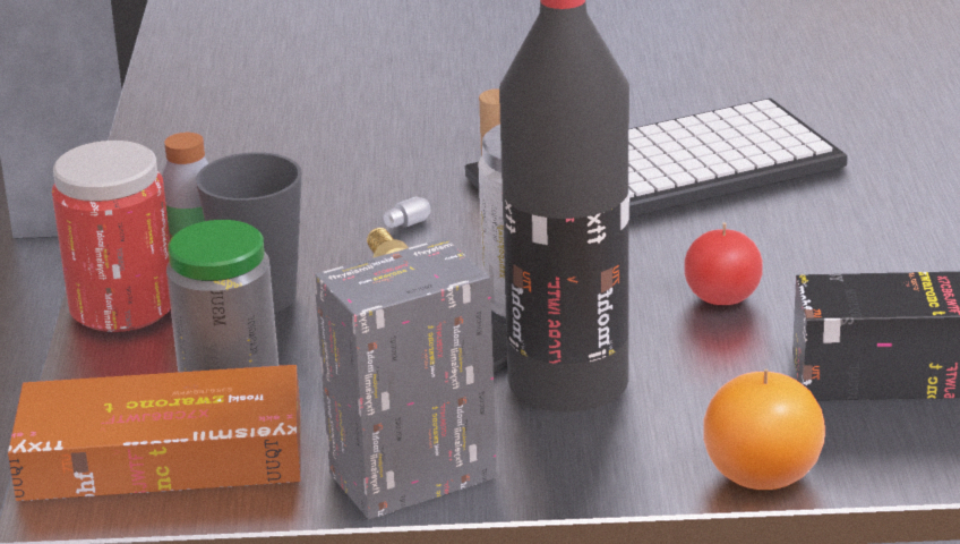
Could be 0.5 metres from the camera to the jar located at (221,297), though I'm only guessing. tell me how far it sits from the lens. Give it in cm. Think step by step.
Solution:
Real span ≈ 10.8 cm
Edges: (213, 220), (227, 369)
Span in the image = √((227 − 213)² + (369 − 220)²) = 150 px
Focal length ≈ 2160 px
Depth = focal length × real span / span in the image = 2160 × 10.8 / 150 = 155.5 cm
